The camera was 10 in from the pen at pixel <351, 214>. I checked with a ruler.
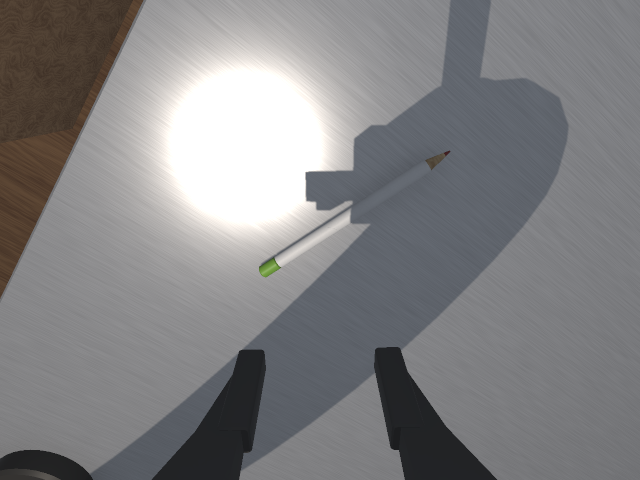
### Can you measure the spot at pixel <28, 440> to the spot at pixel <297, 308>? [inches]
about 11.7 in

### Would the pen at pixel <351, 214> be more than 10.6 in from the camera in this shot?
no

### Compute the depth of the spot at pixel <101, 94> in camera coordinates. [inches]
about 9 in

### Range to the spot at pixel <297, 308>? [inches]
about 11.6 in

